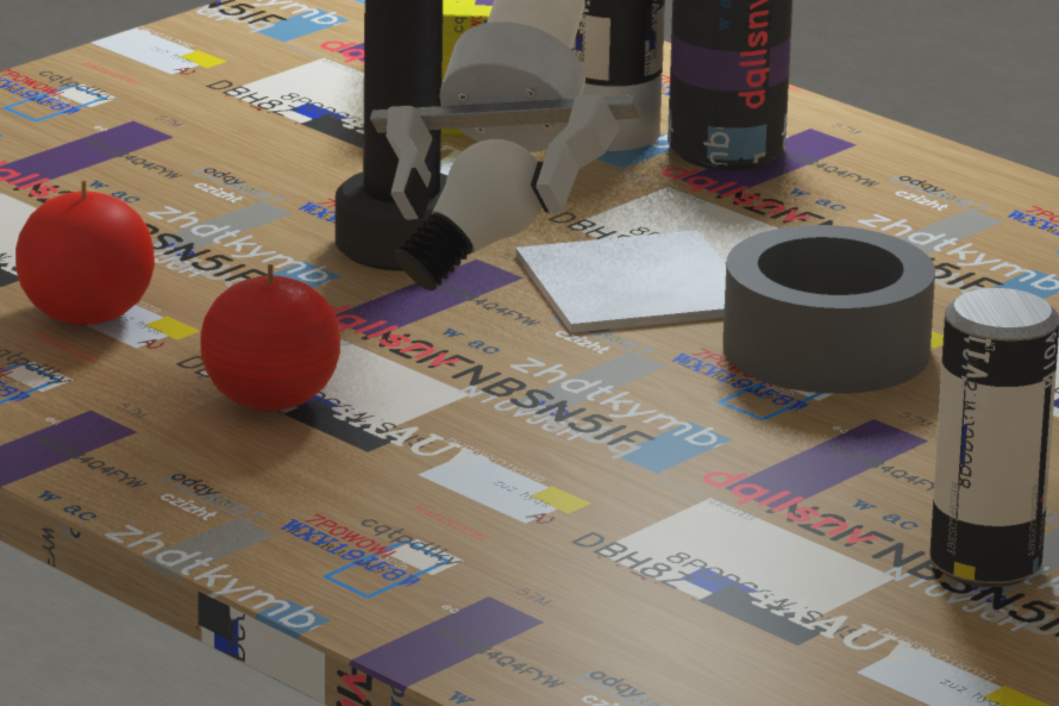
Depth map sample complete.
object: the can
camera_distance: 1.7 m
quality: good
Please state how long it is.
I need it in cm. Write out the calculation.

Distance from the camera = 170.0 cm (from the question)
Endpoints: (982, 586), (1004, 288)
Span in the image = √((1004 - 982)² + (586 - 288)²) = 299 px
Focal length ≈ 4630 px
True span = distance from the camera · span in the image / focal length = 170.0 · 299 / 4630 = 11.0 cm
